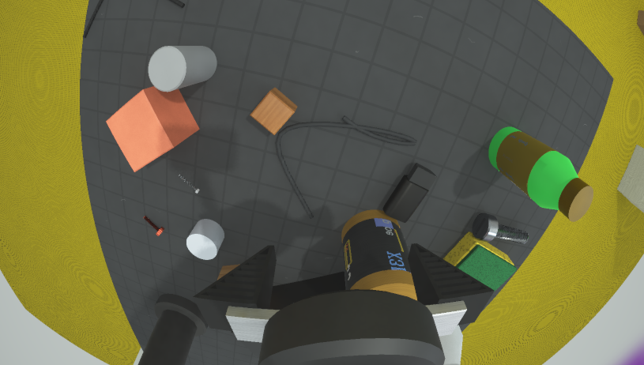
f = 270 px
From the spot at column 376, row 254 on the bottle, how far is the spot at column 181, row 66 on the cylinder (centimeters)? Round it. 19
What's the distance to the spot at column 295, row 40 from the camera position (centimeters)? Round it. 19
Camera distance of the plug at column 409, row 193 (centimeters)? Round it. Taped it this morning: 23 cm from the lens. 23
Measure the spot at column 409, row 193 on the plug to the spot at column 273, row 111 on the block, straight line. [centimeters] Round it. 13
